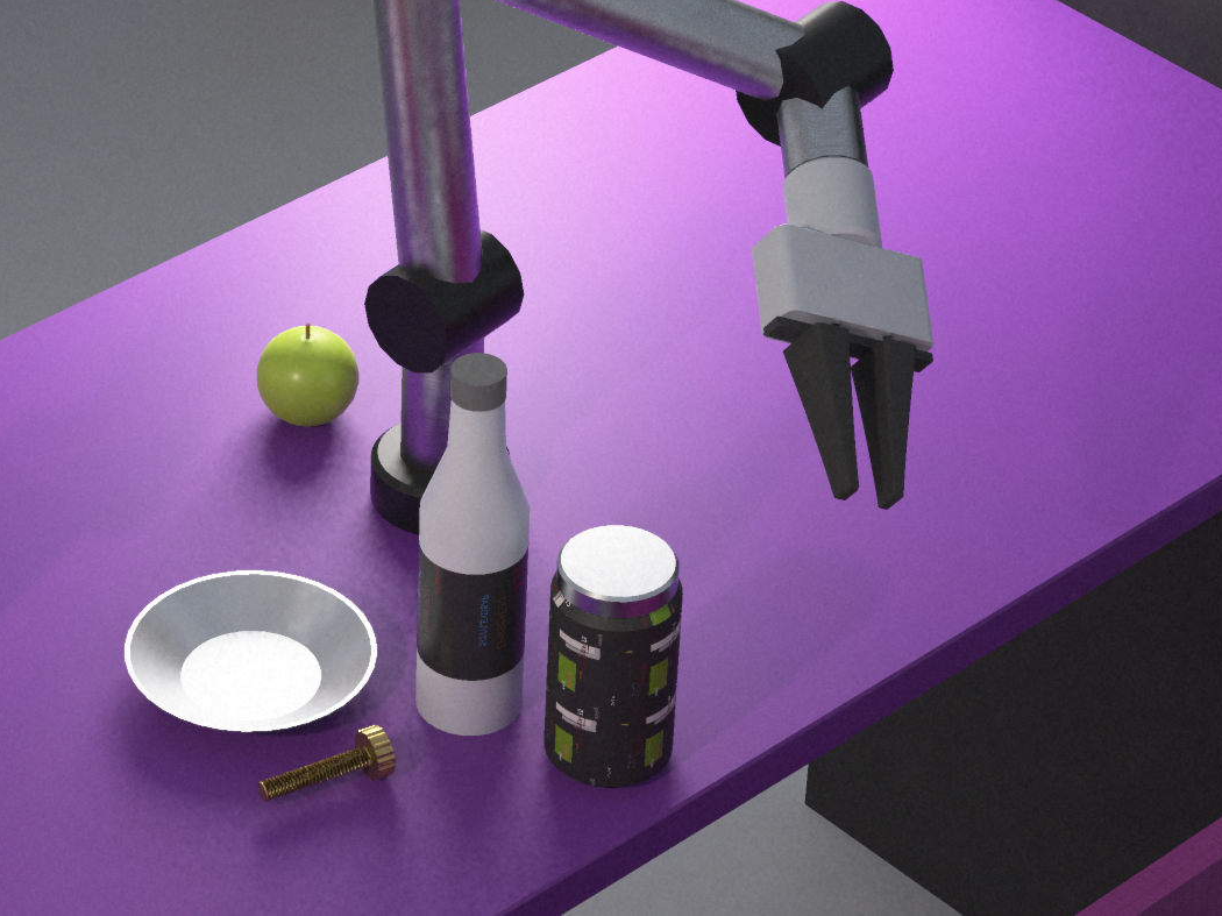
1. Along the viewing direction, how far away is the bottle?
~2.52 m
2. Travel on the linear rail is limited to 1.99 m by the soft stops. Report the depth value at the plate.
~2.64 m
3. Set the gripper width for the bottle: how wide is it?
~0.06 m
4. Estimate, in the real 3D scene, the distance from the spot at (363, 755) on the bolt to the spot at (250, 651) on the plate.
~0.12 m
